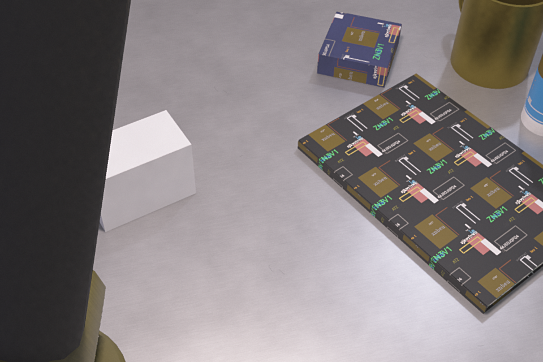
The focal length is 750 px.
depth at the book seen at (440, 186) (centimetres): 71.2
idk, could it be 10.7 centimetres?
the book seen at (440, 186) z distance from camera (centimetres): 71.2
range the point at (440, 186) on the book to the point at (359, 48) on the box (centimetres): 19.5
